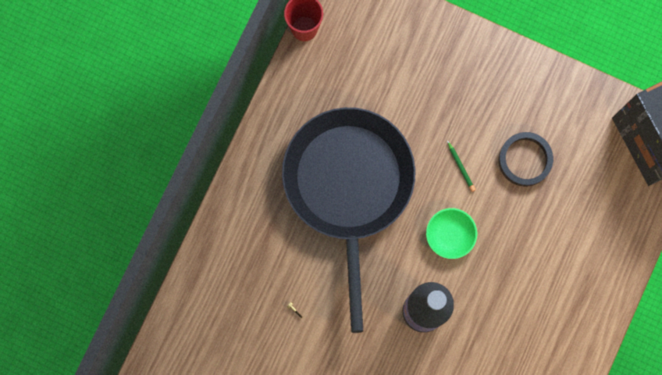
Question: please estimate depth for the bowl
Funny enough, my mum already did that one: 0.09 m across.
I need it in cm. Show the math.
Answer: Actual size = 9.0 cm (your figure)
Endpoints: (434, 250), (469, 216)
Size in pixels = √((469 − 434)² + (250 − 216)²) = 49 px
Focal length ≈ 1400 px
Distance = focal length × actual size ÷ size in pixels = 1400 × 9.0 ÷ 49 = 257.1 cm
